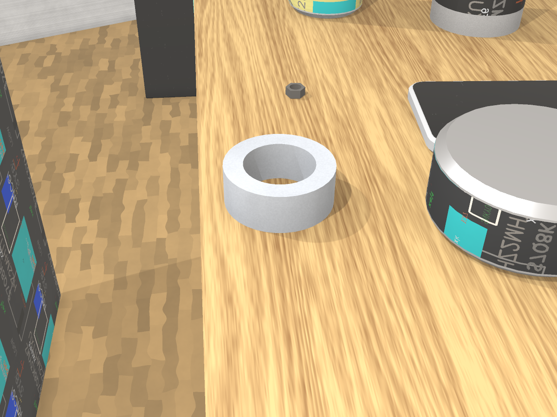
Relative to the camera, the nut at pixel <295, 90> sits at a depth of 15 inches.
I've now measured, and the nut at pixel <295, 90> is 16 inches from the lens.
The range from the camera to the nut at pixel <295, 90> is 16 inches.
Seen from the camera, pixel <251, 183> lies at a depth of 12 inches.
